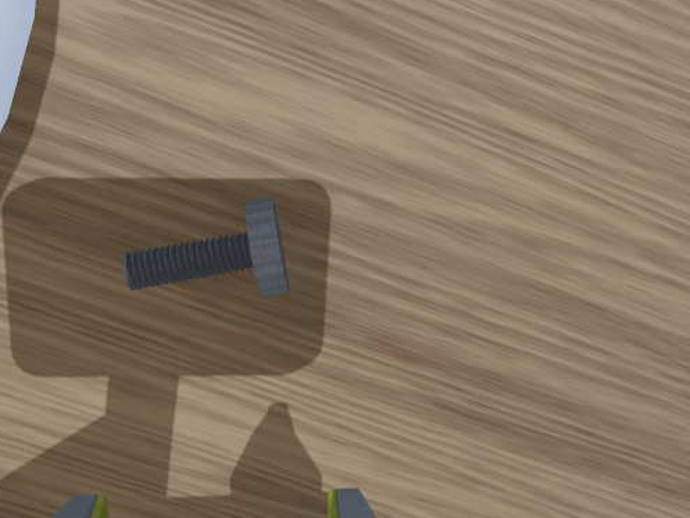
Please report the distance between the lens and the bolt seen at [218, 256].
15.7 centimeters
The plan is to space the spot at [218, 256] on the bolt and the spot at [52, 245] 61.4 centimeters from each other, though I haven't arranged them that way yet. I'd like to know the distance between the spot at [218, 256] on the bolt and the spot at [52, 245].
3.7 centimeters
